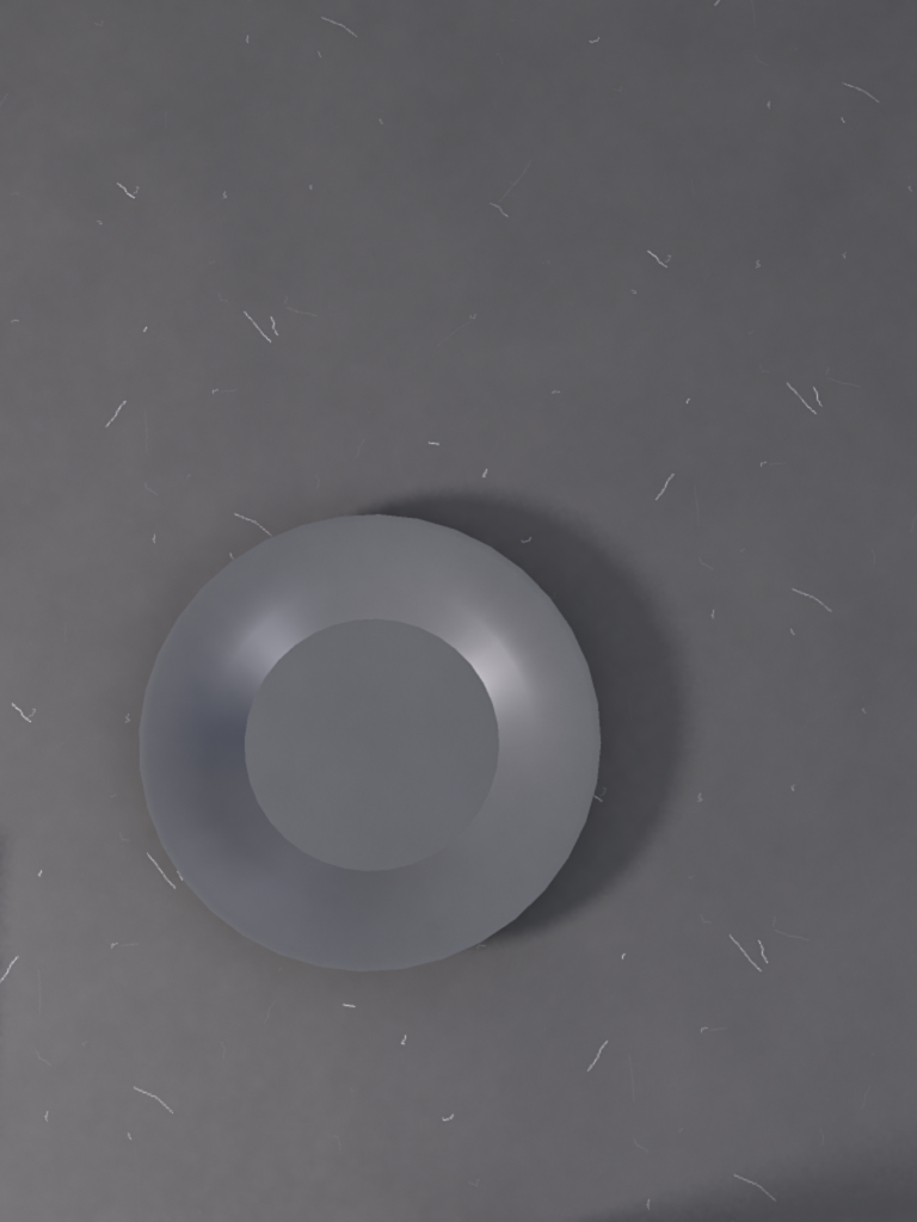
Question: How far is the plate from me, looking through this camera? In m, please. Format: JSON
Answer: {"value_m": 0.66}

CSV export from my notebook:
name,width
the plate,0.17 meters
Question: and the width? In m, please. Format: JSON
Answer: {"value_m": 0.17}

